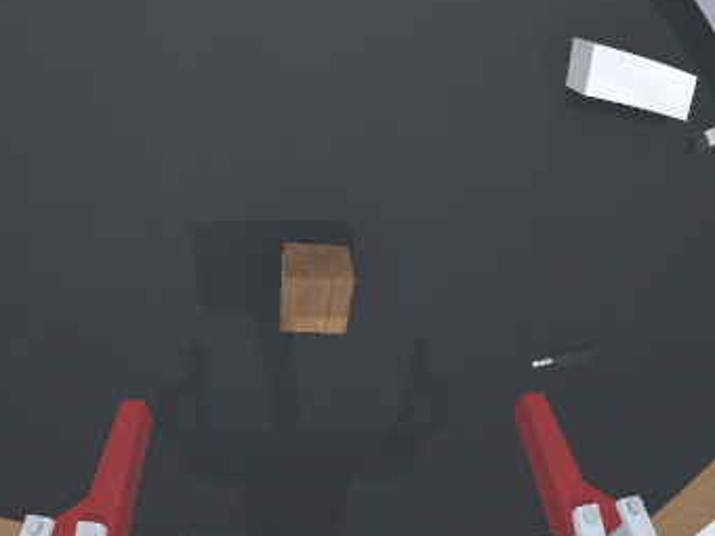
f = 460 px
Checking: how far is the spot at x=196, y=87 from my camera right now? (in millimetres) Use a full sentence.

The range from the camera to the spot at x=196, y=87 is 167 millimetres.

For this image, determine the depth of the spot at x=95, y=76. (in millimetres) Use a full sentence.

The distance from the camera to the spot at x=95, y=76 is 156 millimetres.

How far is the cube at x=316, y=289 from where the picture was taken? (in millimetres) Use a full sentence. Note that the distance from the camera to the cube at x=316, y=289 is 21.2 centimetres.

The camera is separated from the cube at x=316, y=289 by 212 millimetres.

